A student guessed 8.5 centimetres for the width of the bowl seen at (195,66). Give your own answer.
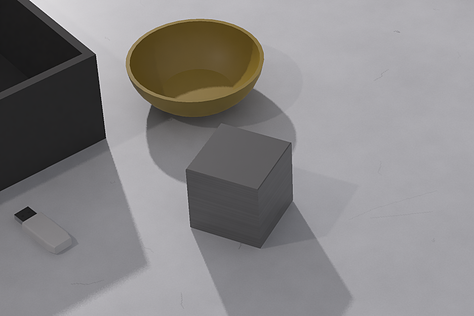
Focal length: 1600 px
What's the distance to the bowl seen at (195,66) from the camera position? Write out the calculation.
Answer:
Real size ≈ 9.8 cm
Edges: (126, 67), (261, 67)
Apparent size = 261 − 126 = 135 px
Depth = focal length × real size / apparent size = 1600 × 9.8 / 135 = 116.1 cm
